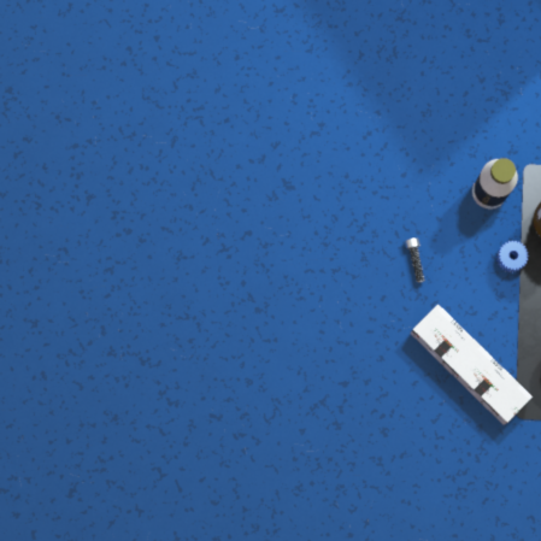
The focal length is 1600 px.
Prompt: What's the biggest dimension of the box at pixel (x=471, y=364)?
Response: Maybe 0.17 m.

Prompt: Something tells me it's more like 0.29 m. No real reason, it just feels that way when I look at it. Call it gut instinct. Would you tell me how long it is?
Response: It's 0.17 m long.

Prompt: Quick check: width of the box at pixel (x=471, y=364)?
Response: Looks like 0.05 m.

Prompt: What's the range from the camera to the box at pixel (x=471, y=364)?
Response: Roughly 2.02 m from the viewpoint.

